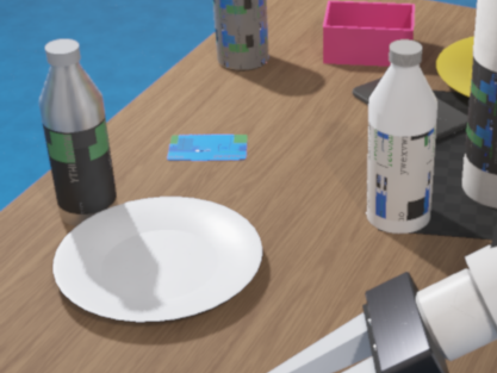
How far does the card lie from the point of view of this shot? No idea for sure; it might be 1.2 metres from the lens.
1.21 metres or so.
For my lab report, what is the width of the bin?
0.11 metres, roughly.
